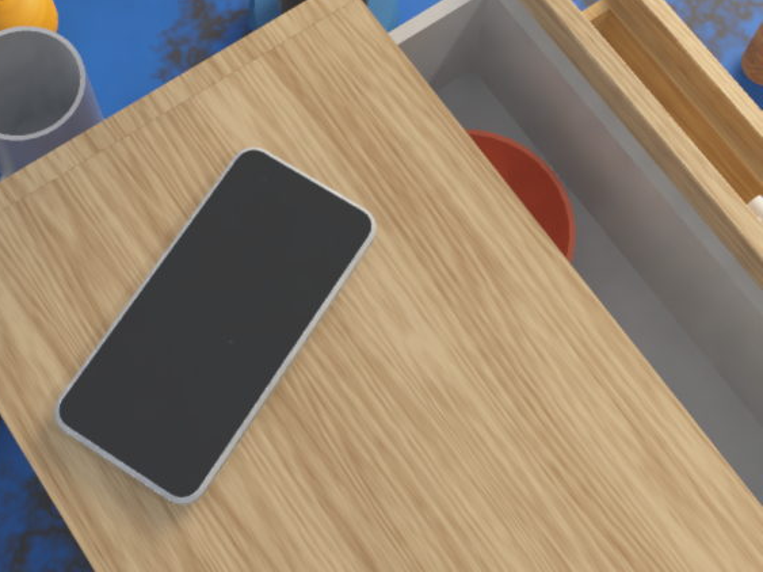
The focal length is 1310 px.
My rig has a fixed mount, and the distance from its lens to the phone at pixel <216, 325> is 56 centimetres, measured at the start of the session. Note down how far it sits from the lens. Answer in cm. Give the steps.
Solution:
Depth ≈ 56.0 cm (from the question)
No estimate is needed, so the answer is 56.0 cm.
